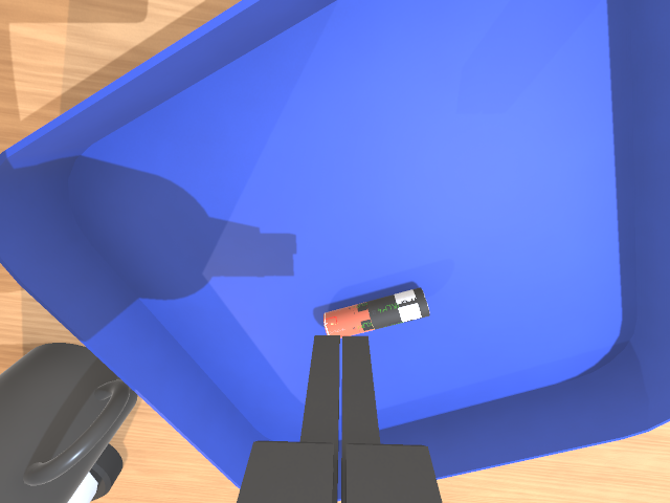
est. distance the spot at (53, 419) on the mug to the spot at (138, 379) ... 2.5 inches
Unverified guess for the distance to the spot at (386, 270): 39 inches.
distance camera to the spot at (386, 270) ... 7.3 inches
